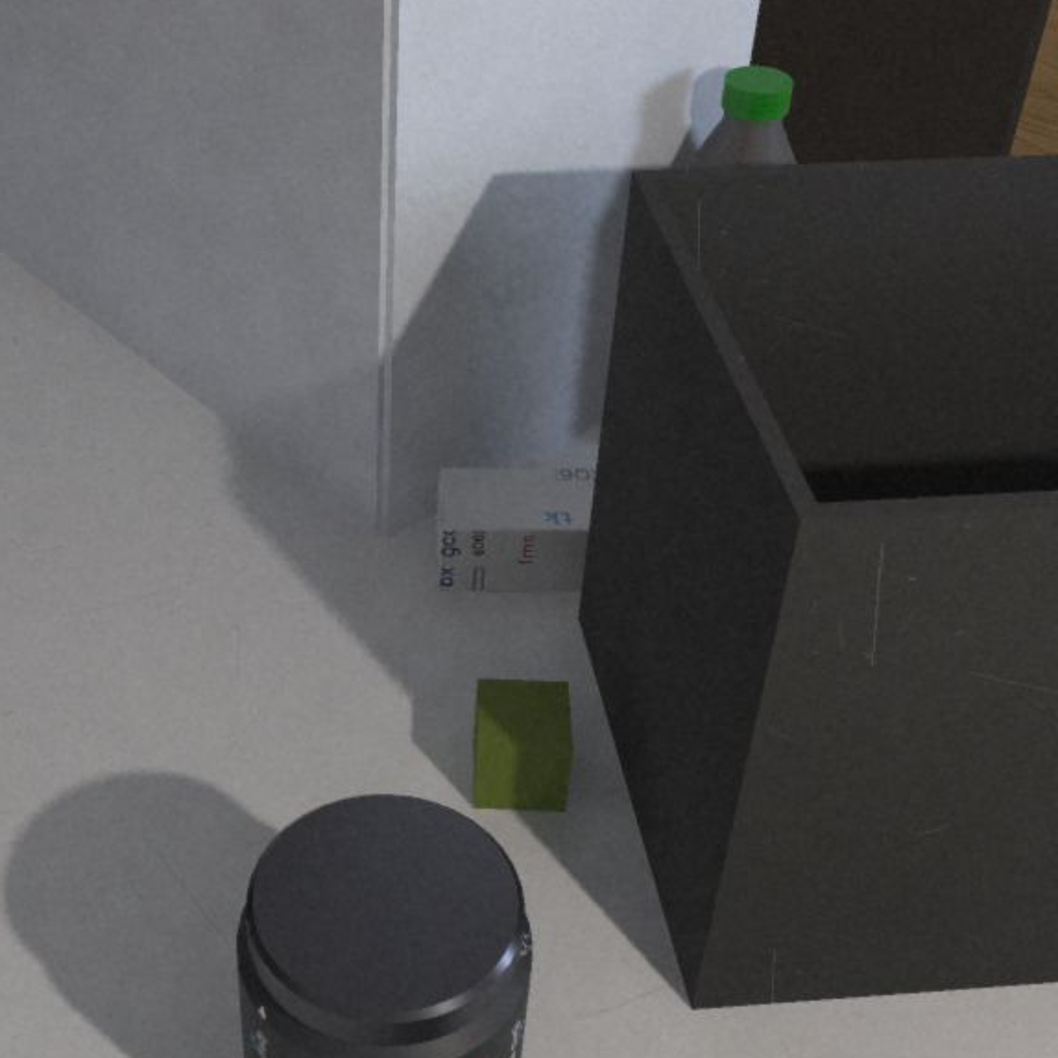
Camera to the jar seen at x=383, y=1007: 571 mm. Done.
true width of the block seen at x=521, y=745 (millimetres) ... 48
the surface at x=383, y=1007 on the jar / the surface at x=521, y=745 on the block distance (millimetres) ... 244
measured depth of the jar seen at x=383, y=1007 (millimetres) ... 571
